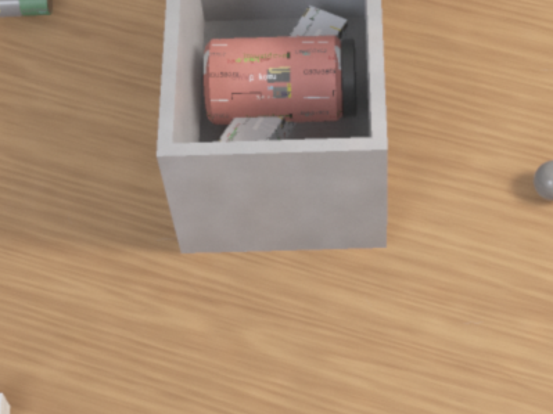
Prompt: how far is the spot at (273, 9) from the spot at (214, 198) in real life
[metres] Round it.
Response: 0.3 m

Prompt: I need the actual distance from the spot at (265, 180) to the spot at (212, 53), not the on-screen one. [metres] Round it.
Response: 0.19 m

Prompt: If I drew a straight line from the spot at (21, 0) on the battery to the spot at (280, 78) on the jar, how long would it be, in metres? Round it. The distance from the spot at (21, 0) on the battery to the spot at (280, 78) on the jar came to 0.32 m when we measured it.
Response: 0.32 m

